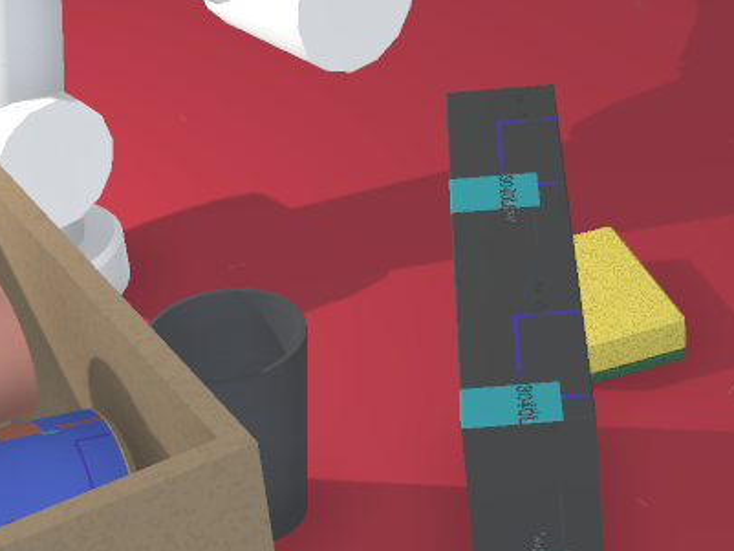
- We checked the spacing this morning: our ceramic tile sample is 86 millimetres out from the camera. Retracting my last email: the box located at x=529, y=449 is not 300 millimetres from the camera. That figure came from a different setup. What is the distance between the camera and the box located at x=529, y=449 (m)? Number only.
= 0.888
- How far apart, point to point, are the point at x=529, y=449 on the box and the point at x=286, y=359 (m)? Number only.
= 0.231
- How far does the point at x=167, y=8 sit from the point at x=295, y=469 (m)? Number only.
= 0.602
